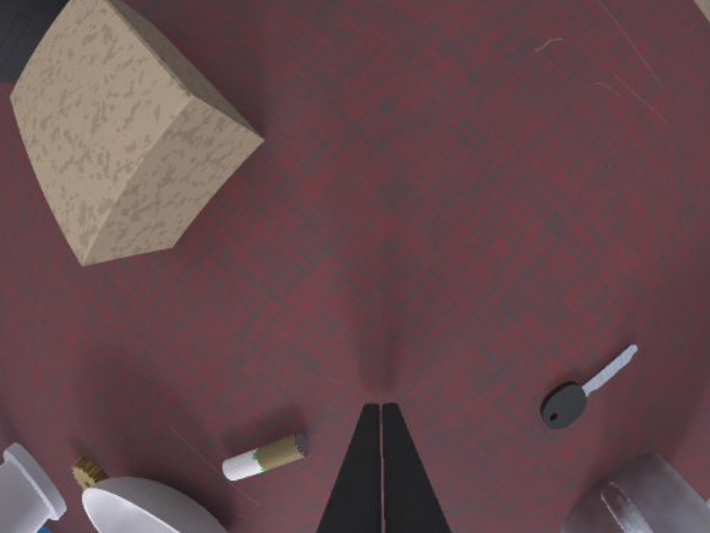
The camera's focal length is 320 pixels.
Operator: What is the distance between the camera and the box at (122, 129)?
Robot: 0.058 metres.
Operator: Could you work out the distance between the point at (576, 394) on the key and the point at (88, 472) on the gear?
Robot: 0.286 metres.
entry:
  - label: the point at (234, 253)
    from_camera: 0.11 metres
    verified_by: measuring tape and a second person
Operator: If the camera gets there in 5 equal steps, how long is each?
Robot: 0.022 metres.
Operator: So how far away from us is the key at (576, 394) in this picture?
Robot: 0.104 metres.
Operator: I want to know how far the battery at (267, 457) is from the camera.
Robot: 0.111 metres.
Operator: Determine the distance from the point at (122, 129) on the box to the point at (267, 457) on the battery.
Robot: 0.124 metres.
